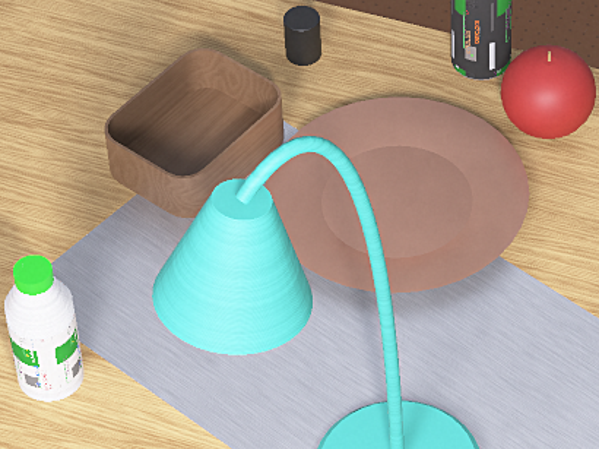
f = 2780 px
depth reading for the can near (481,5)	238 cm.
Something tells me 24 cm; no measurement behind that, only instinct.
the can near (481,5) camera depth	238 cm.
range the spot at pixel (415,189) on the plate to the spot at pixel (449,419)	26 cm.
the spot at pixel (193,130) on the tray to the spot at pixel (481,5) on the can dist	27 cm.
